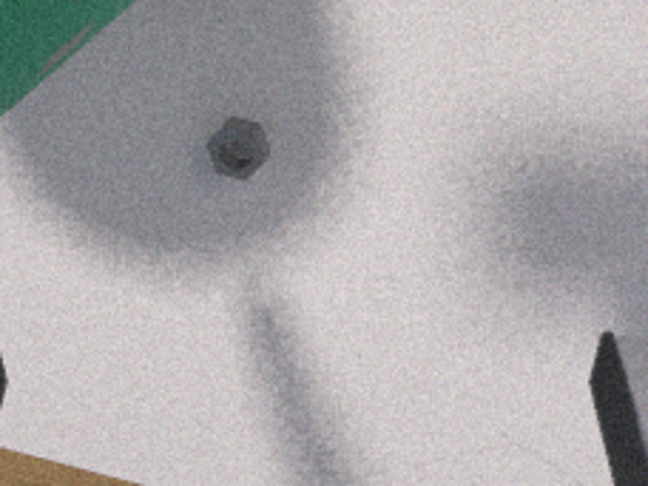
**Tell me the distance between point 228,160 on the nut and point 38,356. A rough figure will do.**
6cm

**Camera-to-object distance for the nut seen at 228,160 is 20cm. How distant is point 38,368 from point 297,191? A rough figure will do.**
7cm

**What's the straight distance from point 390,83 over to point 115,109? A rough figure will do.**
5cm

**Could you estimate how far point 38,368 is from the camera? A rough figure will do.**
23cm

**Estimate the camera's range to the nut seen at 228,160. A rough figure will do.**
20cm

